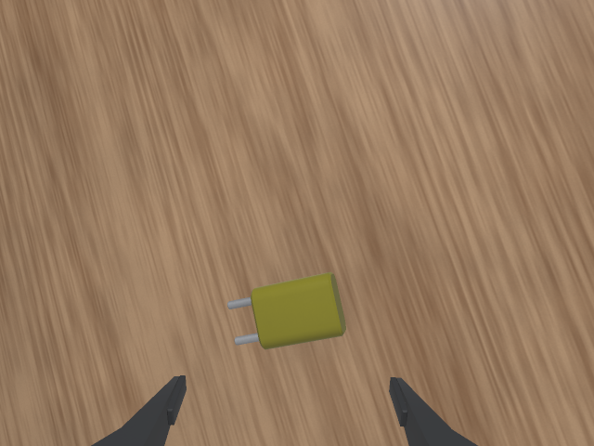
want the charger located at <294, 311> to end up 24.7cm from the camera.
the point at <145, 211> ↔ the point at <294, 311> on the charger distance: 11.1cm
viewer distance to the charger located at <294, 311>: 20.7cm
